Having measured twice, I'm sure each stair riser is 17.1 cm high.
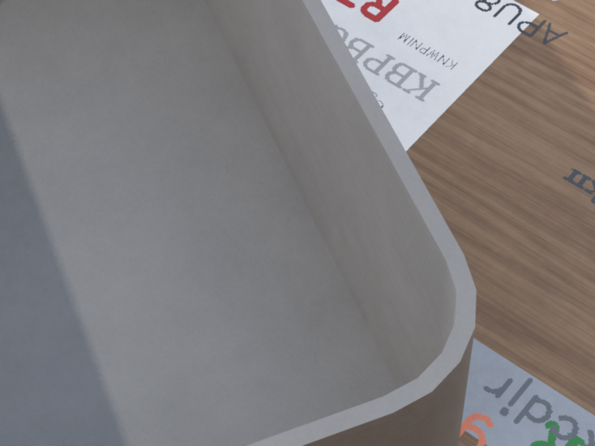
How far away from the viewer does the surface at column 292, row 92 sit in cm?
In camera coordinates, the surface at column 292, row 92 has a depth of 42.5 cm.
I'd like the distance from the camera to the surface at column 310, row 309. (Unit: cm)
The camera sees the surface at column 310, row 309 at a depth of 43.2 cm.
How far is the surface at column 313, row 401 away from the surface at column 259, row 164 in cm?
As the crow flies, the surface at column 313, row 401 to the surface at column 259, row 164 is 8.4 cm.
